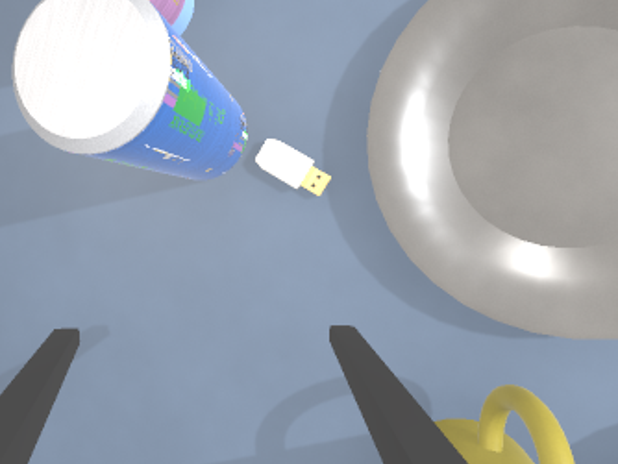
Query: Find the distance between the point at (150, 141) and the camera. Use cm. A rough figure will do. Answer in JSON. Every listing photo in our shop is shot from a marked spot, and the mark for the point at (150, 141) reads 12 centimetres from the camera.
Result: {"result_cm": 12}
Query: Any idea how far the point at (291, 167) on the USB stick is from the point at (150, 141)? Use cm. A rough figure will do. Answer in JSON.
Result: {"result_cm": 10}
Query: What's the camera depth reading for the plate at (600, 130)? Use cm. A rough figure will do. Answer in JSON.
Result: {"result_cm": 21}
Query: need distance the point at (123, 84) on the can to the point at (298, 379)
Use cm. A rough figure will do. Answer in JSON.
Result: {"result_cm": 17}
